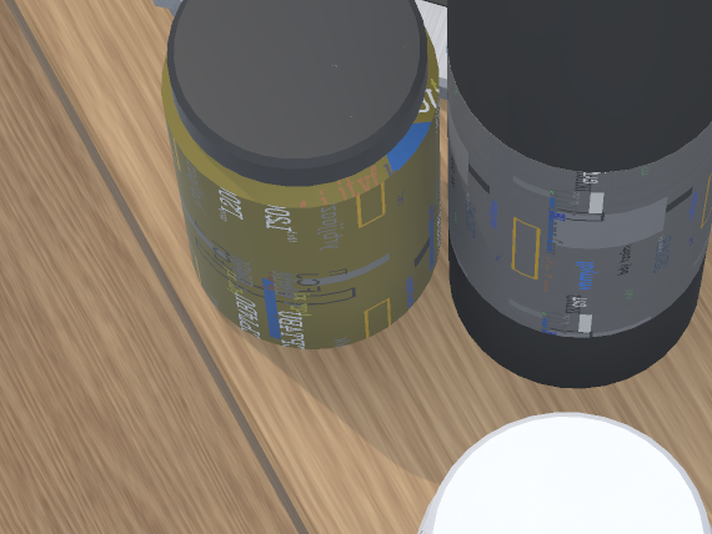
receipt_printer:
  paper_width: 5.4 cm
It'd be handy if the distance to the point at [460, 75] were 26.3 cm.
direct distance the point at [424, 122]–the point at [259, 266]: 6.9 cm
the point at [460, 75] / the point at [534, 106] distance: 3.2 cm
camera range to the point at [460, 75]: 81.6 cm
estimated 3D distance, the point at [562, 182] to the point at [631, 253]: 5.1 cm
